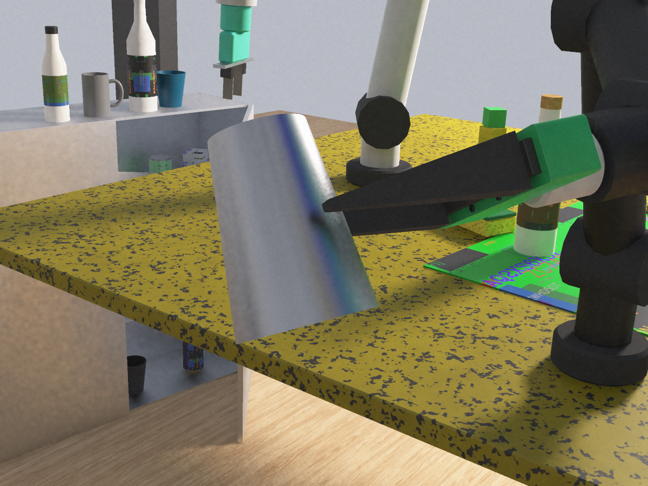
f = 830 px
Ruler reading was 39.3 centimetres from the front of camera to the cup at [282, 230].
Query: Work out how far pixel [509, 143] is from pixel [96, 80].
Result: 166.8 centimetres
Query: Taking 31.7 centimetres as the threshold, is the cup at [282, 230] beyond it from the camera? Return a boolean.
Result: True
